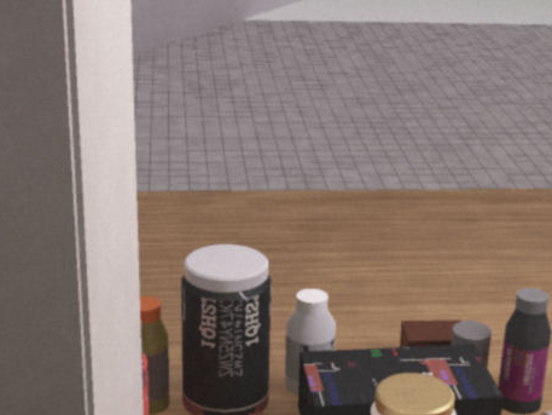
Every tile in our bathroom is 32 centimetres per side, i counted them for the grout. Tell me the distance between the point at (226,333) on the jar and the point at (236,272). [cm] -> approximately 5.5 centimetres
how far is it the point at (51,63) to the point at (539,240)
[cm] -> approximately 105.1 centimetres
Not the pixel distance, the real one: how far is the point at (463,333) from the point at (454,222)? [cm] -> approximately 45 centimetres
